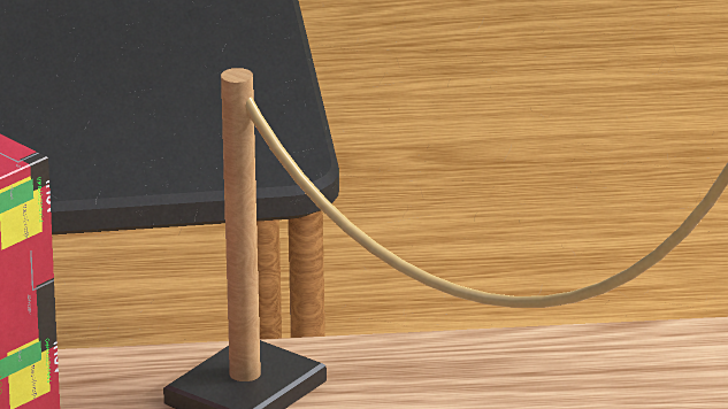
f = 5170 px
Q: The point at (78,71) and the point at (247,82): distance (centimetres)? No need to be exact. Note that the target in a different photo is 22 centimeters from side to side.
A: The straight-line distance between the point at (78,71) and the point at (247,82) is 125 centimeters.
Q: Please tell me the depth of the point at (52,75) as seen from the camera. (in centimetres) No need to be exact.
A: The point at (52,75) sits 427 centimeters from the camera.
